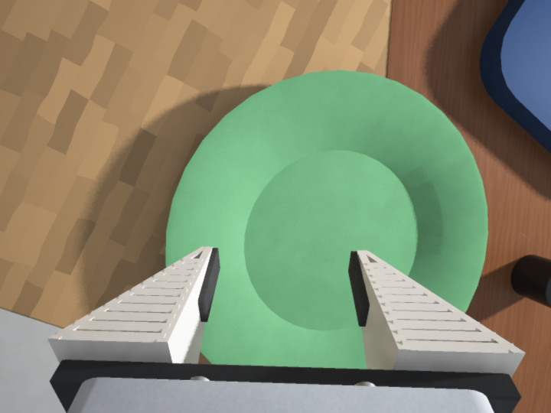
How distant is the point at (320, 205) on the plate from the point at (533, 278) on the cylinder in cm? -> 14.6
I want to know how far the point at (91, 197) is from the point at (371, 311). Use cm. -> 14.9
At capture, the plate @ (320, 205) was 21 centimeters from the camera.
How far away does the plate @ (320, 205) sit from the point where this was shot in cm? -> 21
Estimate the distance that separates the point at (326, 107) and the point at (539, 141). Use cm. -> 15.2
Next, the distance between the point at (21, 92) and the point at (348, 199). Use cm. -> 17.4
